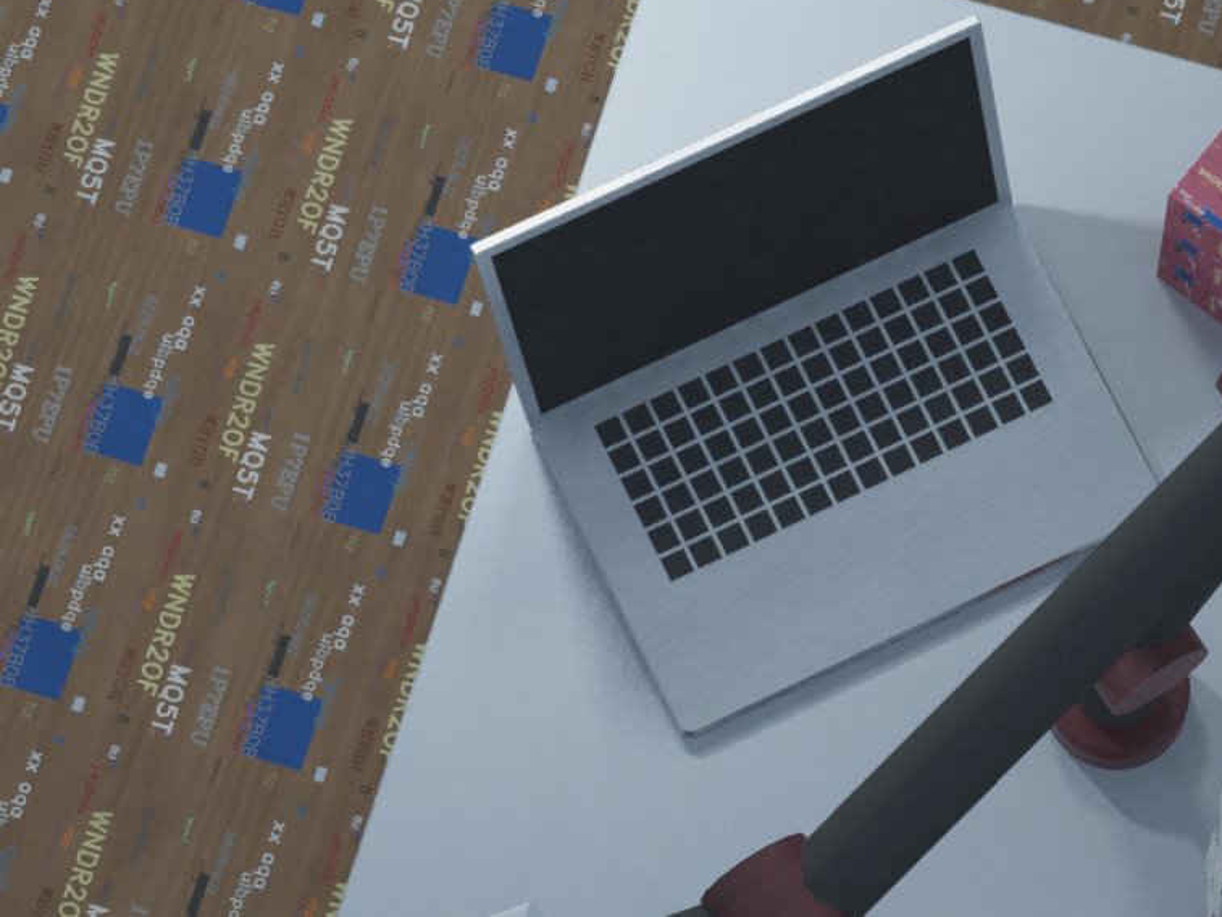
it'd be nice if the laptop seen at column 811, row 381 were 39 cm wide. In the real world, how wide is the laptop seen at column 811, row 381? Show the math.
Distance ~ 369.2 cm
Edge pixels: (564, 500), (1050, 277)
Apparent size = sqrt((1050 - 564)**2 + (500 - 277)**2) = 535 px
Focal length ~ 5940 px
Physical size = distance * apparent size / focal length = 369.2 * 535 / 5940 = 33.3 cm
